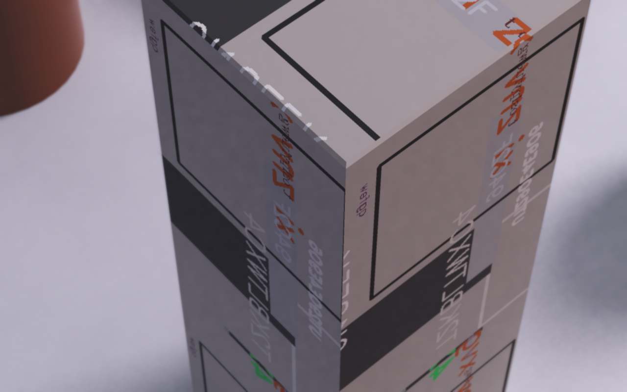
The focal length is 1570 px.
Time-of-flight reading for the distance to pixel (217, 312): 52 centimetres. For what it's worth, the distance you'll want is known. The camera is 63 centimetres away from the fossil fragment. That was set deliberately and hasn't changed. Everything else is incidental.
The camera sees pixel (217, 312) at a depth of 52 centimetres.
